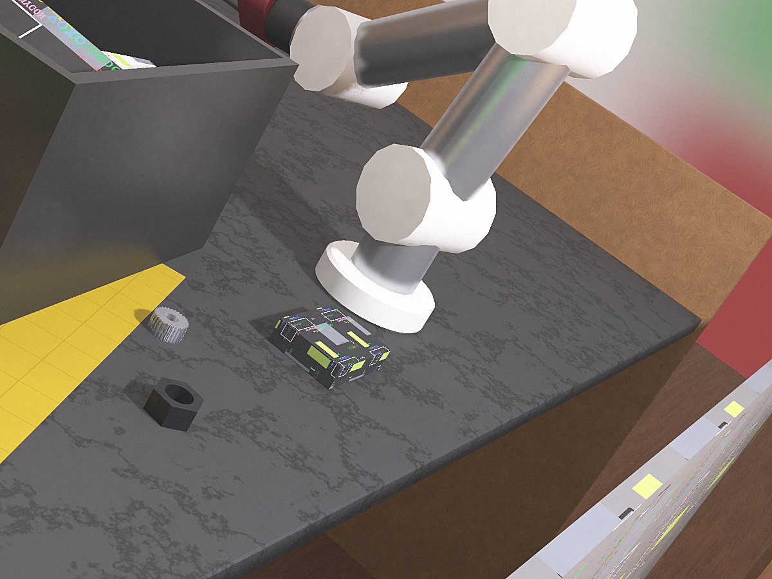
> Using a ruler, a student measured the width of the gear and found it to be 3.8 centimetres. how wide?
3.8 centimetres
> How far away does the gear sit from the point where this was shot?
124 centimetres
